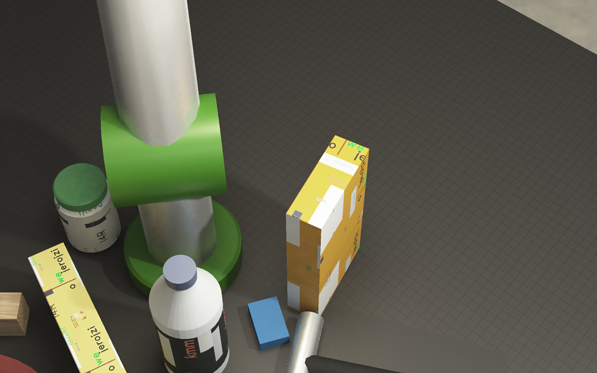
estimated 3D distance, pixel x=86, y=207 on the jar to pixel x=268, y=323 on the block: 22.6cm
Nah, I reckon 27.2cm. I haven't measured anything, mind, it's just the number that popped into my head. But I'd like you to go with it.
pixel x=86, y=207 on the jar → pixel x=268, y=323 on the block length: 22.6cm
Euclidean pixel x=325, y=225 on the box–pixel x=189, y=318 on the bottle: 15.1cm
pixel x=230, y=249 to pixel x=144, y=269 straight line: 9.4cm
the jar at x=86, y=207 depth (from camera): 101.2cm
